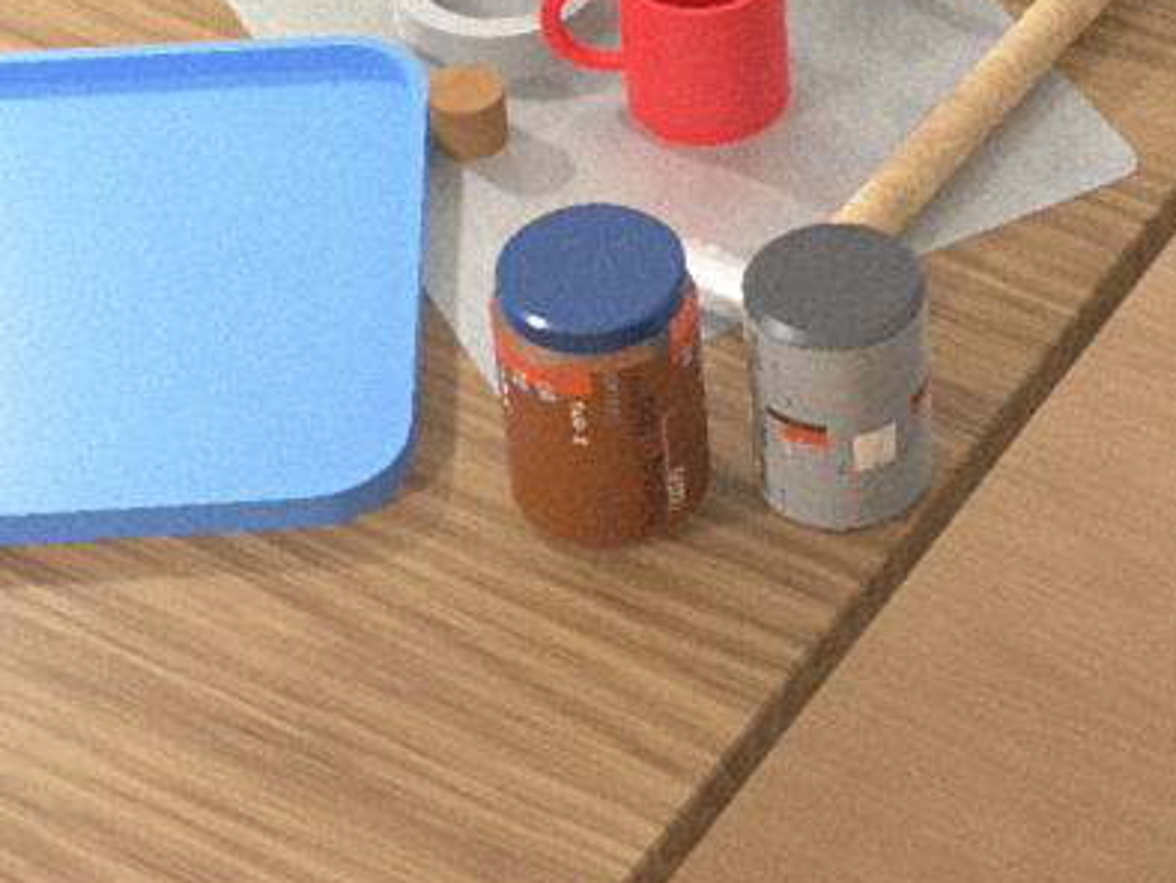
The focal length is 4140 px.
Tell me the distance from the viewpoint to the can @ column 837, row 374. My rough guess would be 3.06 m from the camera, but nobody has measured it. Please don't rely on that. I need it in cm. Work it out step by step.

Real span ~ 12.6 cm
Endpoints: (831, 222), (842, 529)
Span in the image = sqrt((842 - 831)**2 + (529 - 222)**2) = 307 px
Distance from the camera = focal length * real span / span in the image = 4140 * 12.6 / 307 = 169.9 cm
